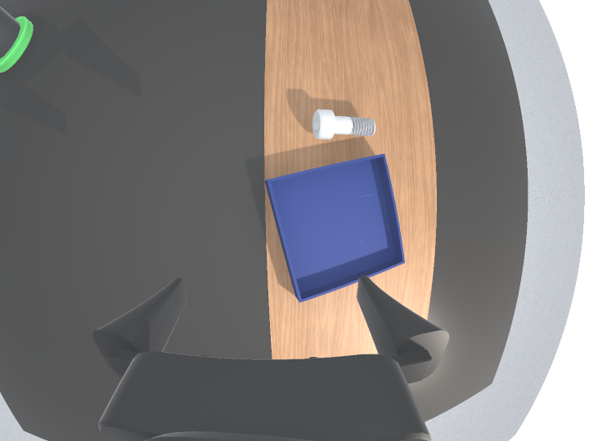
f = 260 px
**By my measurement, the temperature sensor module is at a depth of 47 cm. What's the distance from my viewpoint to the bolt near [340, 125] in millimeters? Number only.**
245

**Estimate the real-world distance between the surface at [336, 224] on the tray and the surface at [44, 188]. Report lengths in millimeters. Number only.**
344

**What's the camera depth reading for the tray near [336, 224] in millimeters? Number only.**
275

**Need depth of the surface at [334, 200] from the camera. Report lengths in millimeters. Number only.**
273

